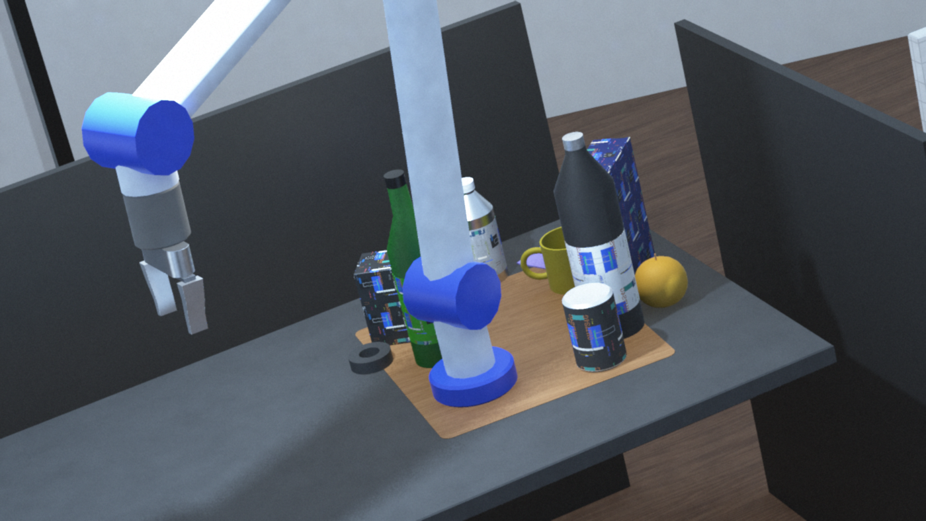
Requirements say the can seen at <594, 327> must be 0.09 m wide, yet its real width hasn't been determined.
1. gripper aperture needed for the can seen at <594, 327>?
0.07 m
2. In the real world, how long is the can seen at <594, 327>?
0.13 m
